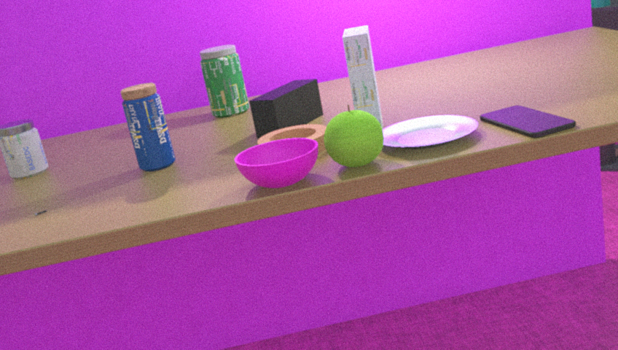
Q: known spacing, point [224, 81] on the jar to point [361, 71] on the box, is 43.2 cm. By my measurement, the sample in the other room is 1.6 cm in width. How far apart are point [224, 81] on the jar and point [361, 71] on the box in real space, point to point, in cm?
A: 43.2 cm
